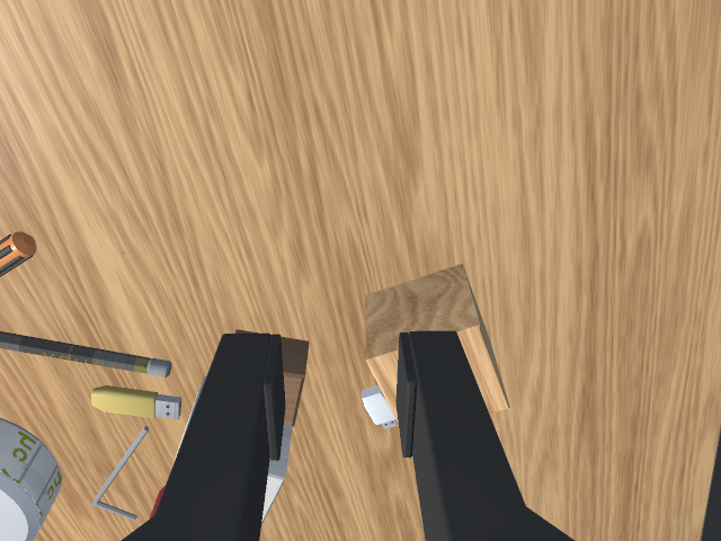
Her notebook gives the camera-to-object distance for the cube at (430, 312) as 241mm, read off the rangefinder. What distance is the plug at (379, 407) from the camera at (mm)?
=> 299mm
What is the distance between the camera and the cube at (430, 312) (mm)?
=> 241mm
